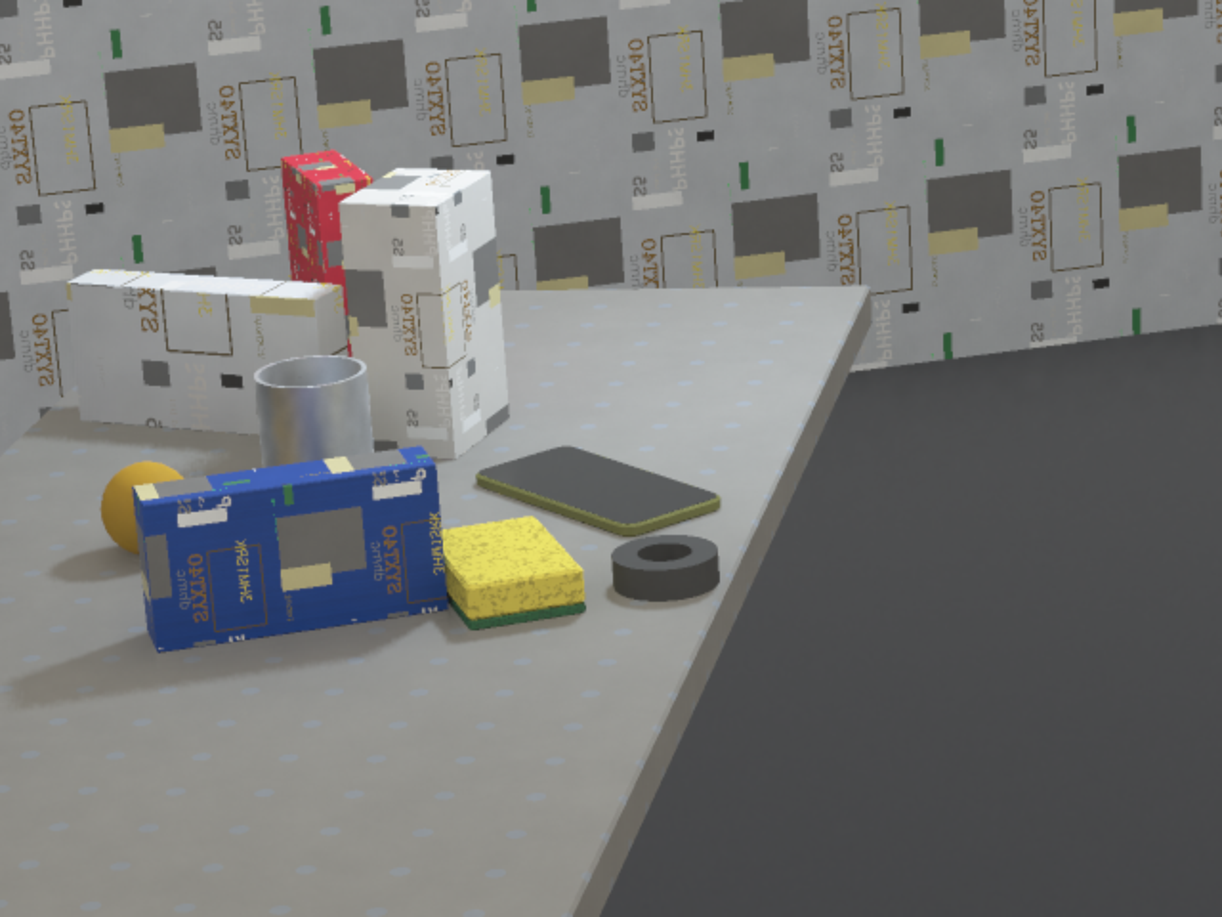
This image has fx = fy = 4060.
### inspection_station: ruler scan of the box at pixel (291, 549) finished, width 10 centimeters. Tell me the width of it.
10 centimeters

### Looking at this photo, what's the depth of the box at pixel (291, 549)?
242 centimeters

